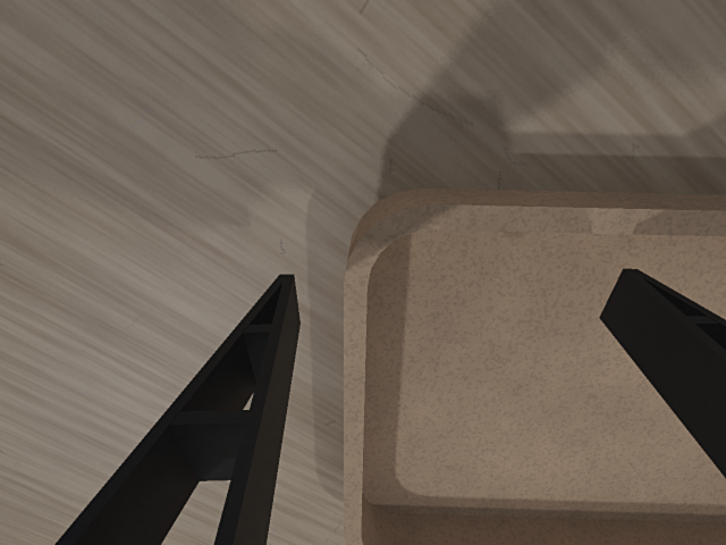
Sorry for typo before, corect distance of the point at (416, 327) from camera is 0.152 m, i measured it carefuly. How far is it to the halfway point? 0.076 m
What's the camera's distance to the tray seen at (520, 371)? 0.159 m
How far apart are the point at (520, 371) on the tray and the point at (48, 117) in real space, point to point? 0.202 m
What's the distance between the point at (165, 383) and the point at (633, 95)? 0.214 m
